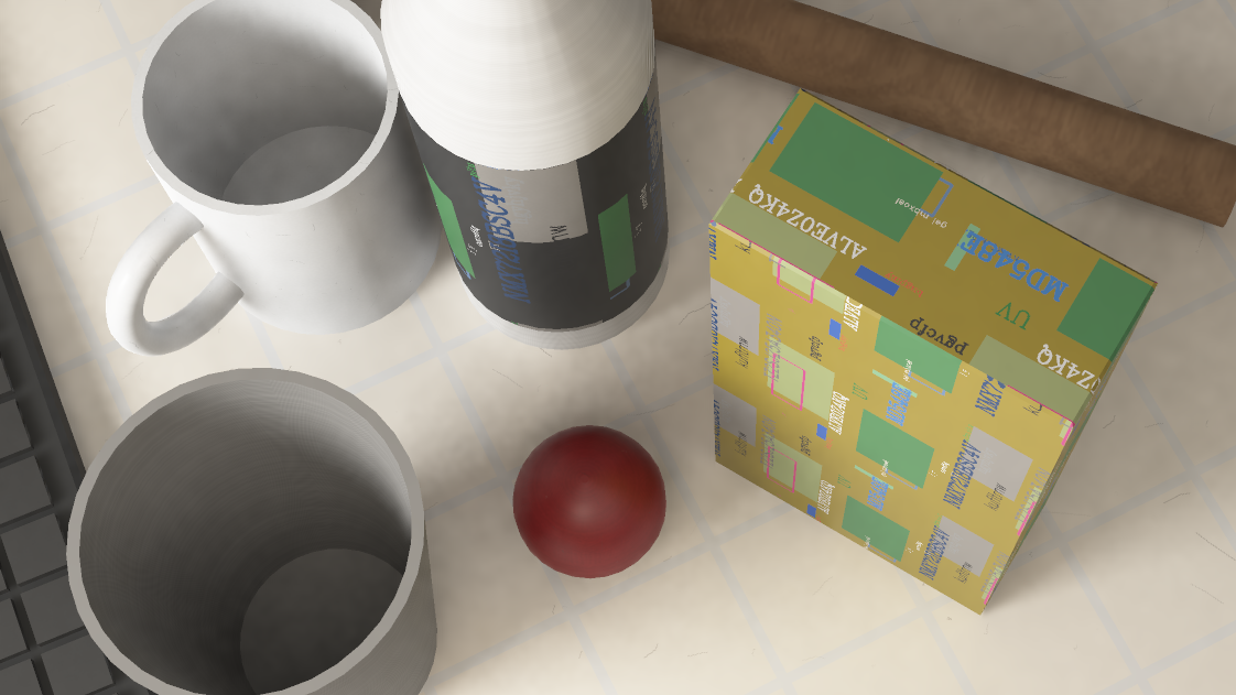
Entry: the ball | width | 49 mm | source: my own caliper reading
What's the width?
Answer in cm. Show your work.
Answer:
True span = 4.9 cm (as stated)
There's nothing to calculate: the width is 4.9 cm.
